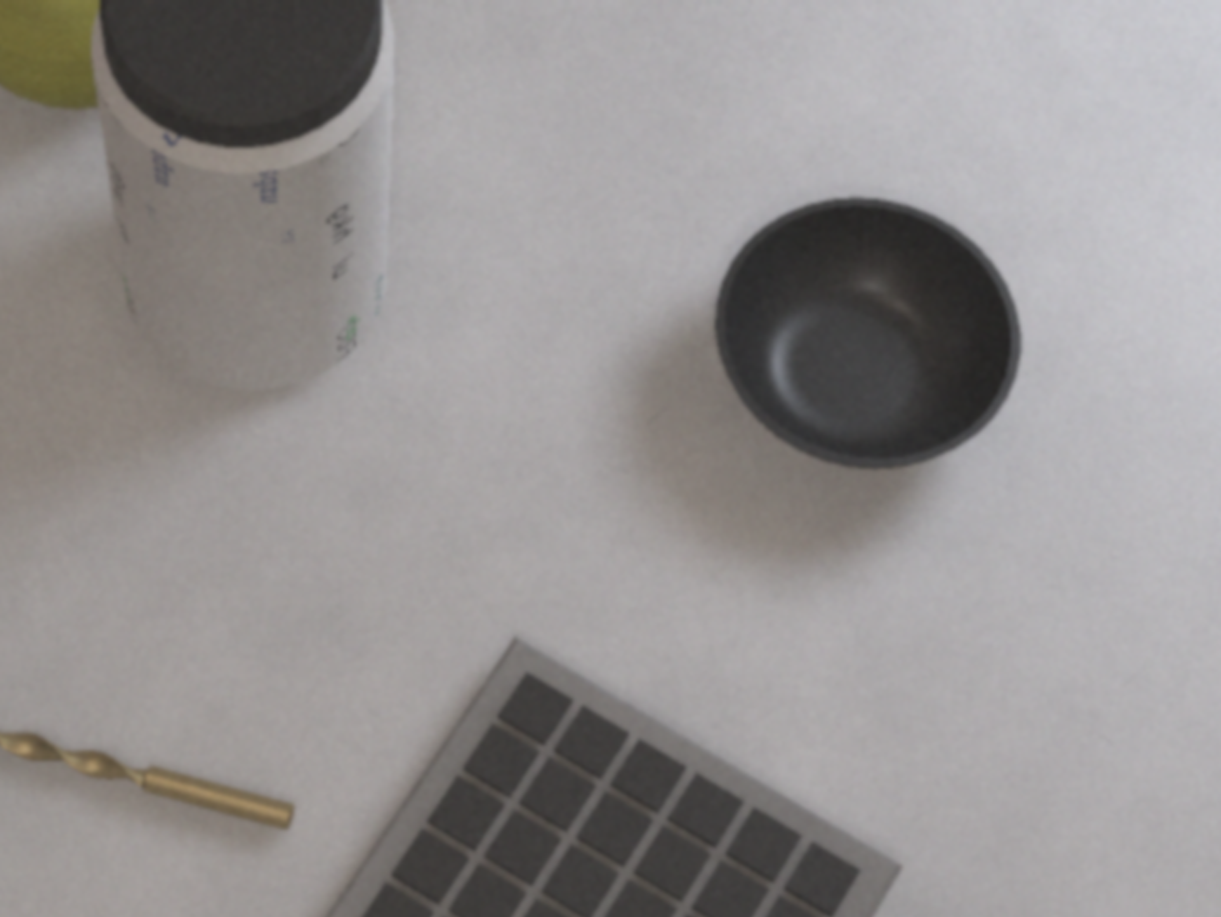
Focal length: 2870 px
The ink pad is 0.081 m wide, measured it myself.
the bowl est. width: 0.092 m
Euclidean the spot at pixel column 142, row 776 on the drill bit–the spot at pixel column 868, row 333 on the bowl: 0.267 m
